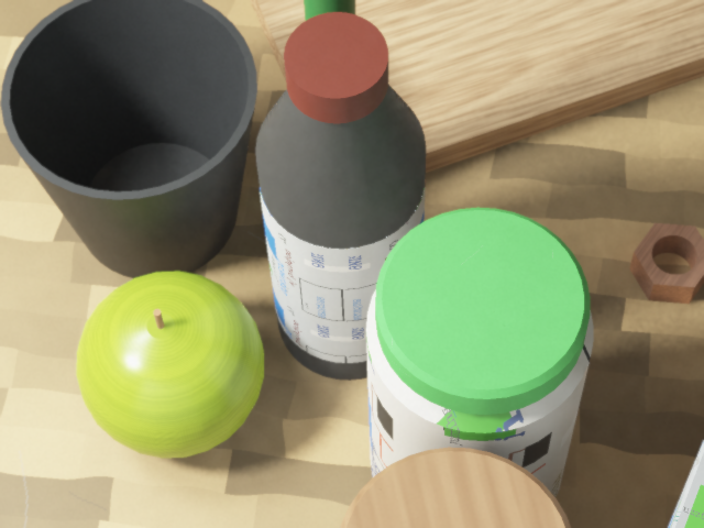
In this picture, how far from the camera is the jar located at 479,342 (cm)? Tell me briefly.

49.1 centimetres or so.

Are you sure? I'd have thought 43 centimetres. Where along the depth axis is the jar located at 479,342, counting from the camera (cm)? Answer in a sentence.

The depth is 49.1 centimetres.

